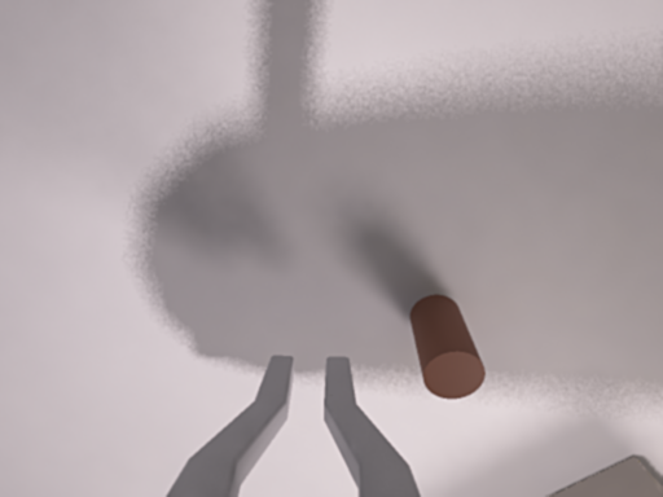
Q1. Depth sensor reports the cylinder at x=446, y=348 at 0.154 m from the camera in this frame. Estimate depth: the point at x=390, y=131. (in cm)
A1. 15.9 cm

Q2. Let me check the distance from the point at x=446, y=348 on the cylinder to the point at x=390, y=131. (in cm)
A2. 8.4 cm

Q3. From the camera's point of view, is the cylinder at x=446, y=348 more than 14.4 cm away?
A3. yes

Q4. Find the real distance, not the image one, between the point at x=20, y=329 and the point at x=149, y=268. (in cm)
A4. 8 cm

